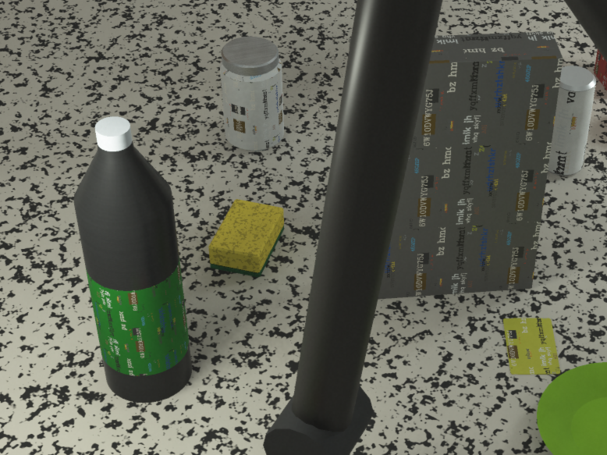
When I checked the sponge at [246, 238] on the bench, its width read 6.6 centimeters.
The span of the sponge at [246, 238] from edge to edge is 6.6 centimeters.
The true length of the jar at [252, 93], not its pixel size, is 13.9 centimeters.
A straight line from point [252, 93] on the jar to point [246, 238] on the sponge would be 20.9 centimeters long.
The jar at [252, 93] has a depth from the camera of 156.6 centimeters.
